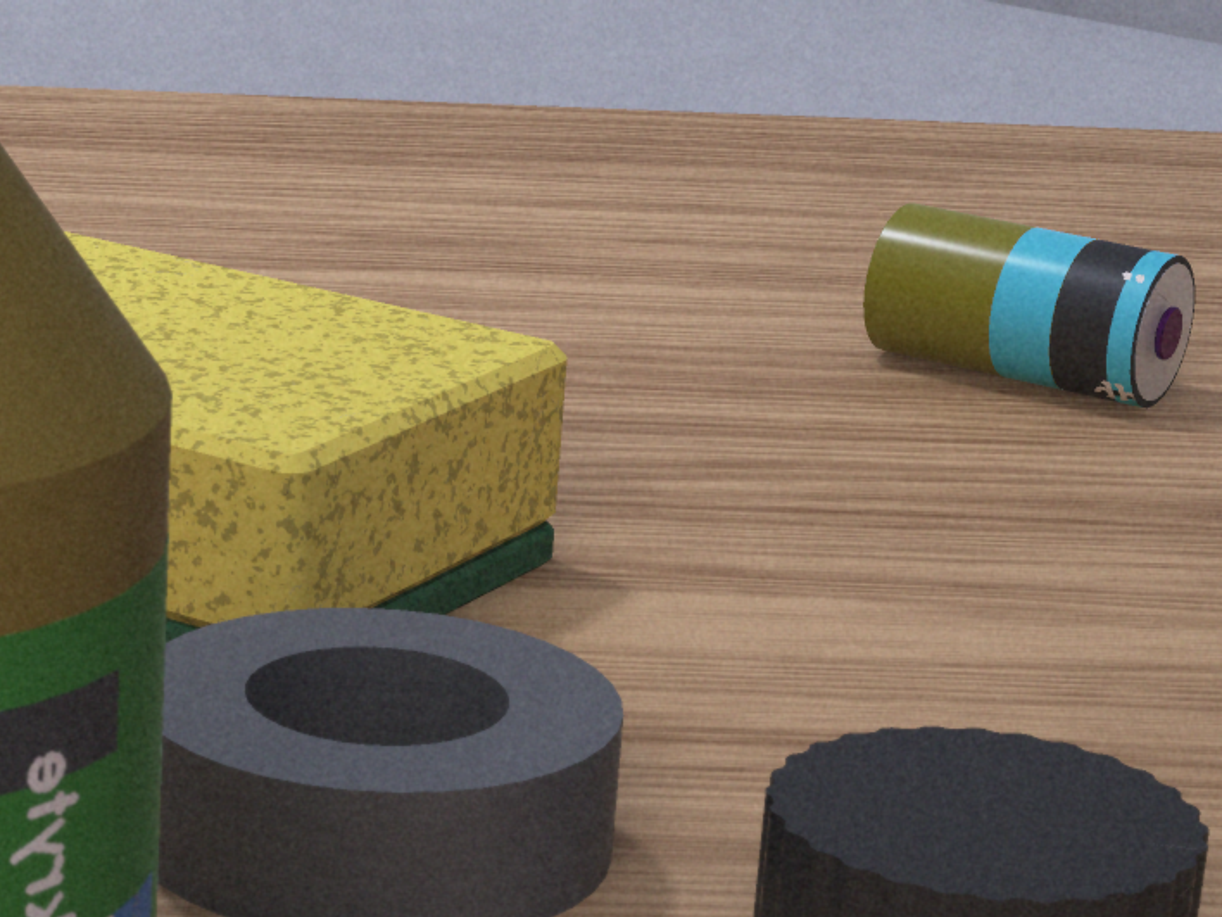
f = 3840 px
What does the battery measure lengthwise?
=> 5.5 cm.
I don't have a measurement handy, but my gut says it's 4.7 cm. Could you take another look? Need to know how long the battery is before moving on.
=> 5.5 cm.
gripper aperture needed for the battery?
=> 2.5 cm.
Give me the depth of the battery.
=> 64.4 cm.
